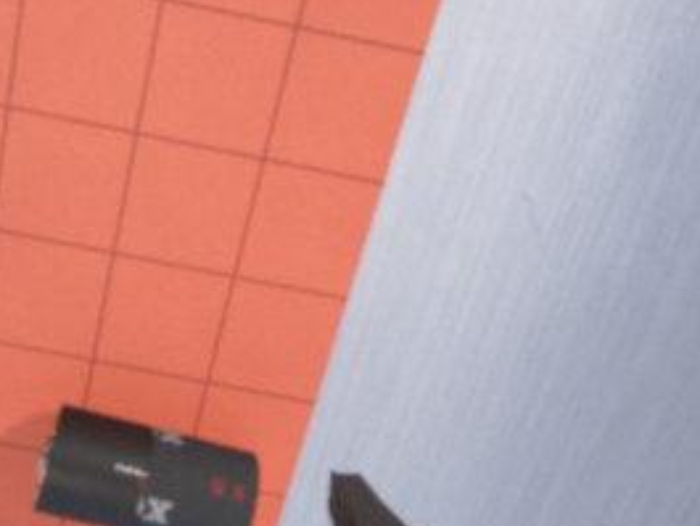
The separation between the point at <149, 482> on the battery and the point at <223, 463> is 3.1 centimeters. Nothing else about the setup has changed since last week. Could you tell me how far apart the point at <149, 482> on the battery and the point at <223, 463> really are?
3.1 centimeters
